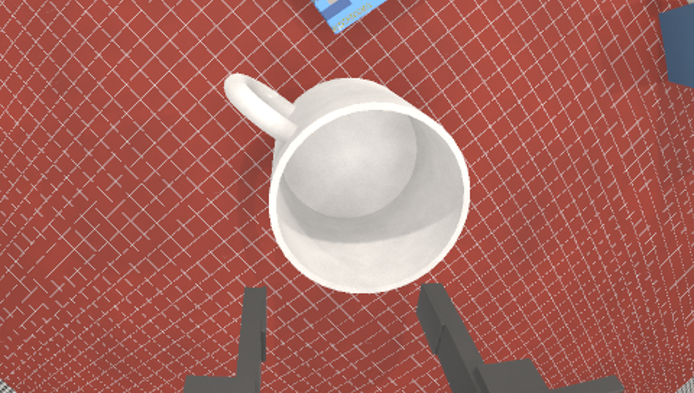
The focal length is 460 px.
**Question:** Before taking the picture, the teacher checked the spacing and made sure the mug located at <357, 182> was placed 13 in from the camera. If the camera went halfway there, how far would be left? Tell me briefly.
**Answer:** It works out to 6.5 in.

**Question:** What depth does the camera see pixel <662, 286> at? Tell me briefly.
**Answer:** That's 16.6 in.

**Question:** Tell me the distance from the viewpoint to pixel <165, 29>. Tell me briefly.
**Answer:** 11 in from the camera.

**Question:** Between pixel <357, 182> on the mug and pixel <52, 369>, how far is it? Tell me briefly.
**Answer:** It comes to 13.9 in.

